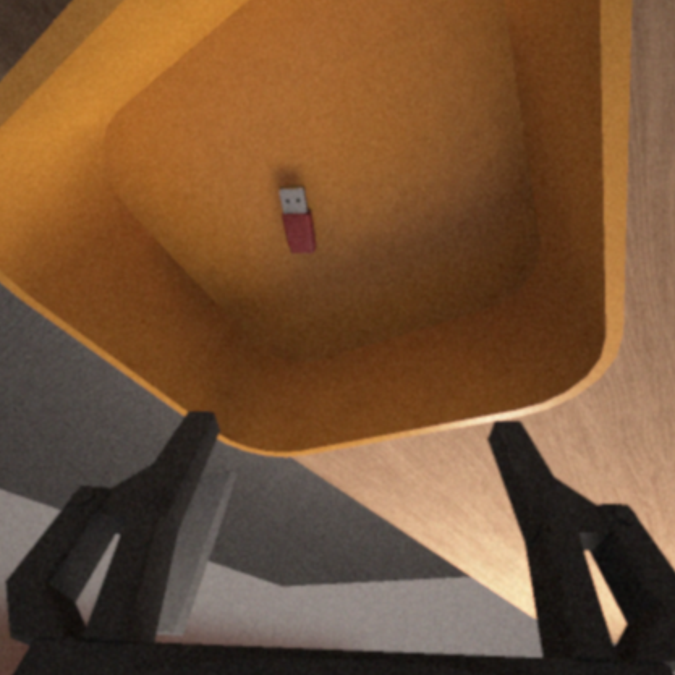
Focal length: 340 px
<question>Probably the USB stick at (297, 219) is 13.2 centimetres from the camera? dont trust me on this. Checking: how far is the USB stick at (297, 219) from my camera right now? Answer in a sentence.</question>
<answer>It's 17 centimetres away.</answer>
